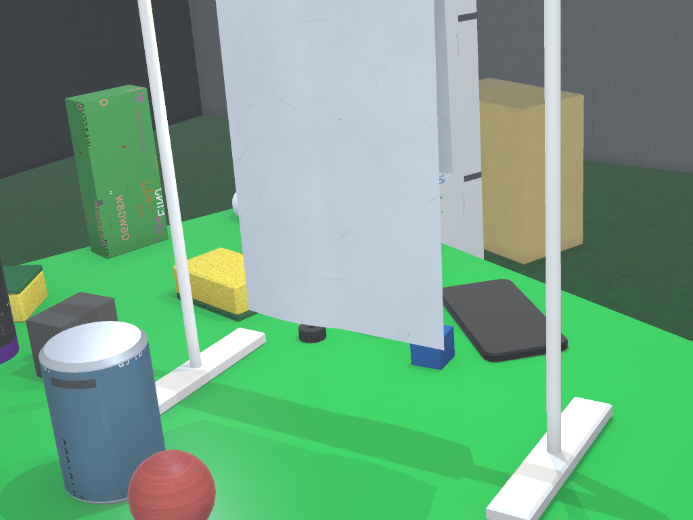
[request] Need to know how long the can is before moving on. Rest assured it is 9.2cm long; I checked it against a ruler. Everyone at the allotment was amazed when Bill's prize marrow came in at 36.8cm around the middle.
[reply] 9.2cm
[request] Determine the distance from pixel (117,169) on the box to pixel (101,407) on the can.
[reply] 38.6cm
